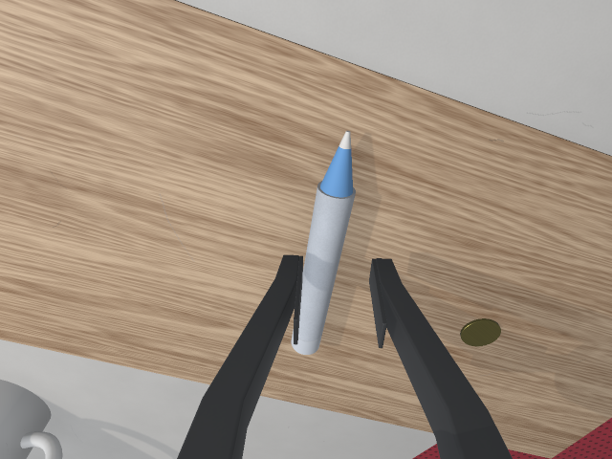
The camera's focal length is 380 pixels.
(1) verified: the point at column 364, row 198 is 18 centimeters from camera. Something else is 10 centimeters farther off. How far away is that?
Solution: 28 centimeters.
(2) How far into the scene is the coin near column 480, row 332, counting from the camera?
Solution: Approx. 22.6 centimeters.
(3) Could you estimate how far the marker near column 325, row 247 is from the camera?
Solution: Approx. 17.6 centimeters.
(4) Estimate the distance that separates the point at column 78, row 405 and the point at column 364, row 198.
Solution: Approx. 27.8 centimeters.
